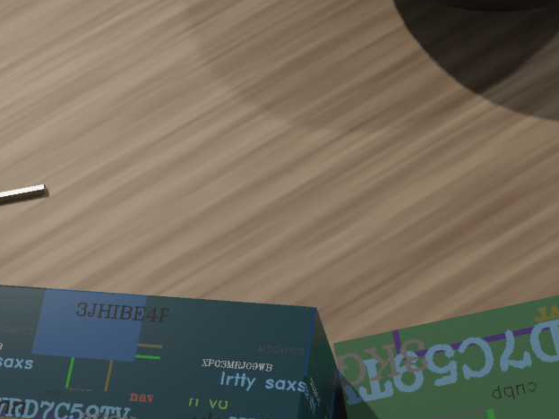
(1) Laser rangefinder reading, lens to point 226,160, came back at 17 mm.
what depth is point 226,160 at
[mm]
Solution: 17 mm can't be right. It looks like about 554 mm.
